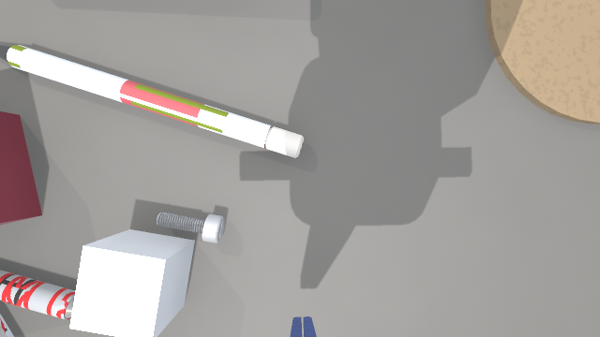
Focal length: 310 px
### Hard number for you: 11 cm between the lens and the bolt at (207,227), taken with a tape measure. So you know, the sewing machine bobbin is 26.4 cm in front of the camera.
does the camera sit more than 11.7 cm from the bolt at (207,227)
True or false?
false

